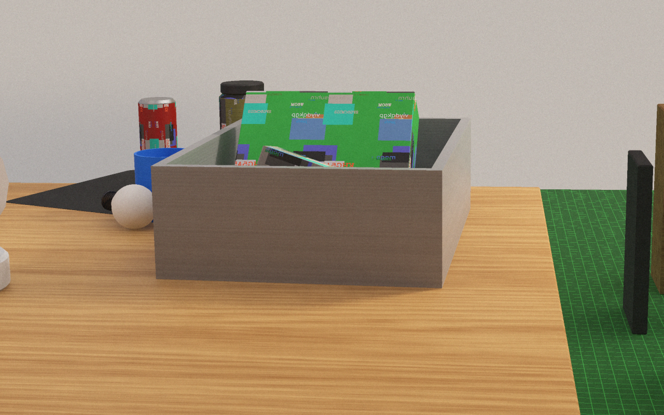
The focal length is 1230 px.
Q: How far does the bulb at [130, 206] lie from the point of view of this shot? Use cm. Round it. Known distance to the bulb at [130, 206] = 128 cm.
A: 128 cm
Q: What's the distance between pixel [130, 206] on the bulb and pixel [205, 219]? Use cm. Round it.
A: roughly 22 cm
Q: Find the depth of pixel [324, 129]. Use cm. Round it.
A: roughly 124 cm
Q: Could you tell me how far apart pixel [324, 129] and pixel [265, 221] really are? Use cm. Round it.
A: roughly 20 cm
